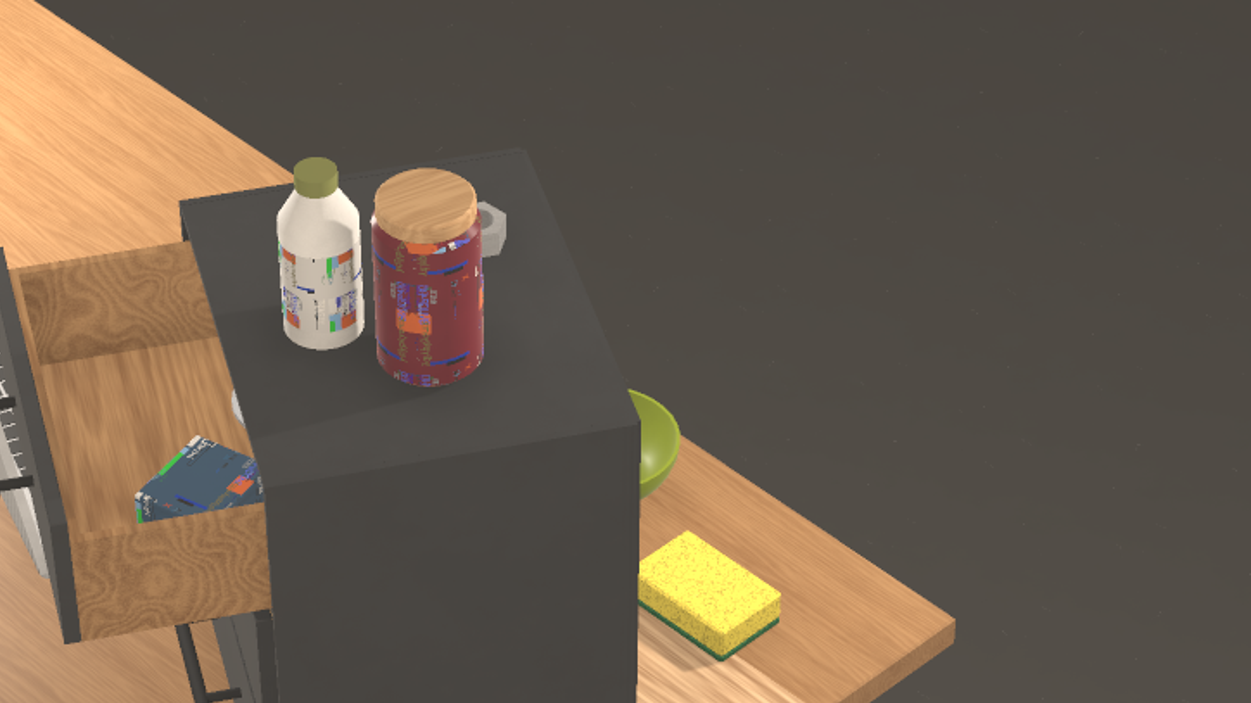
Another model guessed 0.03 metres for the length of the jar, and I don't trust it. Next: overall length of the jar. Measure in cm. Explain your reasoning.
Distance ~ 251.4 cm
Opposite edges: (425, 168), (430, 385)
Size in the image = sqrt((430 - 425)**2 + (385 - 168)**2) = 217 px
Focal length ~ 3680 px
Physical size = distance * size in the image / focal length = 251.4 * 217 / 3680 = 14.8 cm
